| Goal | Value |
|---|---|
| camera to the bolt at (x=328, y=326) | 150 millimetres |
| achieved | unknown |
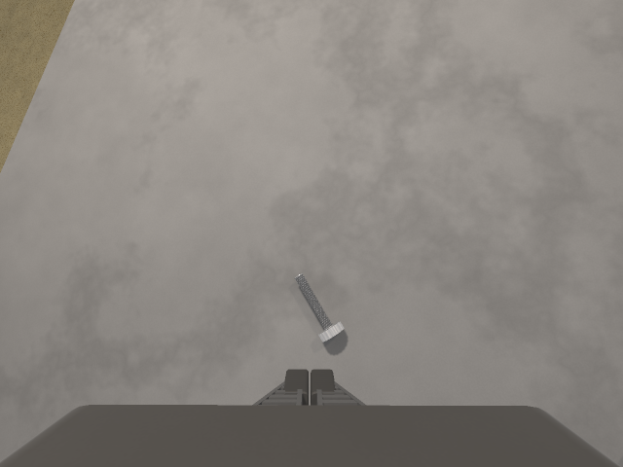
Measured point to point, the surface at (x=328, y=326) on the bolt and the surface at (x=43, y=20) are 2015 millimetres apart.
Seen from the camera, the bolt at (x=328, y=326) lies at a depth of 161 millimetres.
